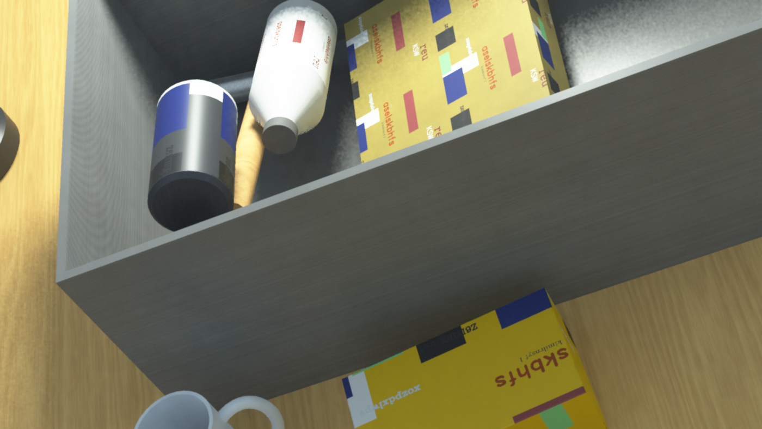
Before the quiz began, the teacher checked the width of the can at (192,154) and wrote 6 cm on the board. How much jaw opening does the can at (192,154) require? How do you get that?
True span ≈ 6.0 cm (from the question)
No estimate is needed, so the answer is 6.0 cm.
